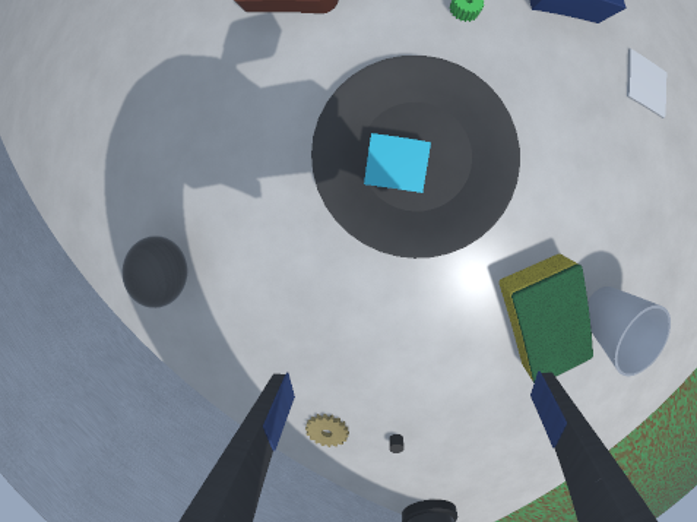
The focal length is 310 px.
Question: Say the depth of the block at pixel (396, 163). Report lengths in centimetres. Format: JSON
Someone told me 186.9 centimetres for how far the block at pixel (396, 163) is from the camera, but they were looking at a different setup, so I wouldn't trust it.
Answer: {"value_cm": 22}

